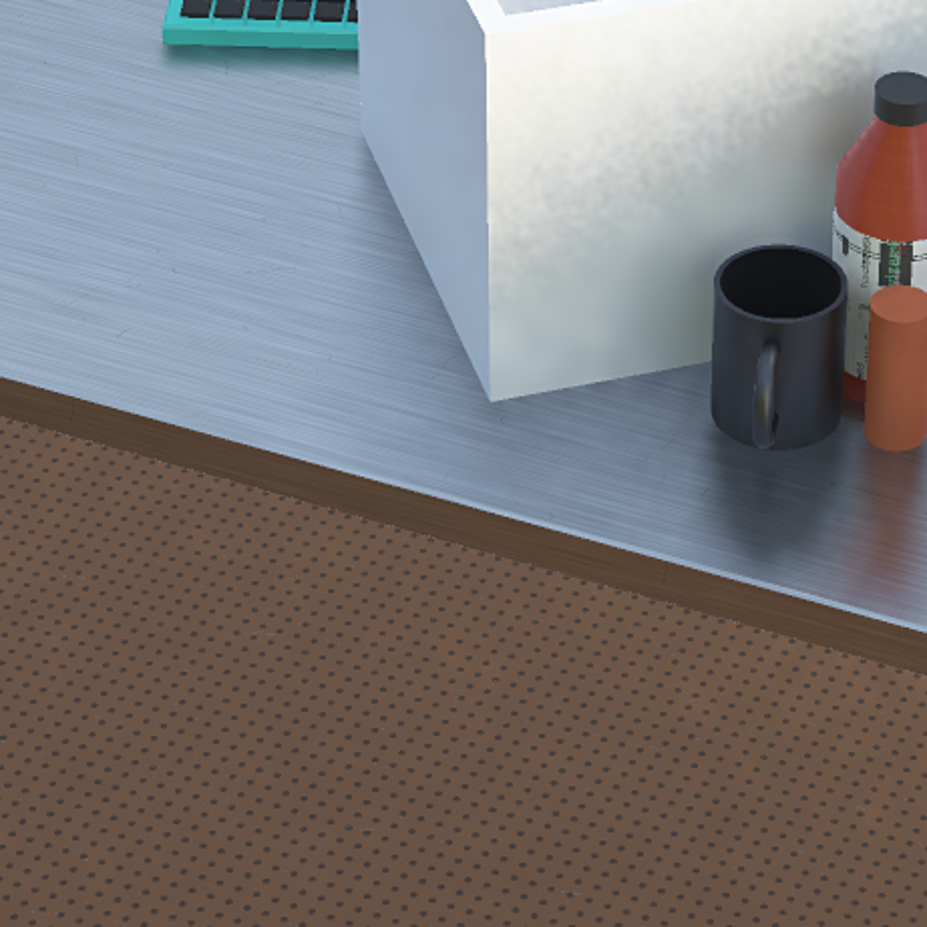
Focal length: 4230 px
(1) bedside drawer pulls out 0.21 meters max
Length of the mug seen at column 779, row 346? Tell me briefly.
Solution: The longest visible dimension of the mug seen at column 779, row 346 is 0.1 meters.
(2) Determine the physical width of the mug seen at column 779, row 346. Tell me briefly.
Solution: The mug seen at column 779, row 346 measures 0.07 meters across.
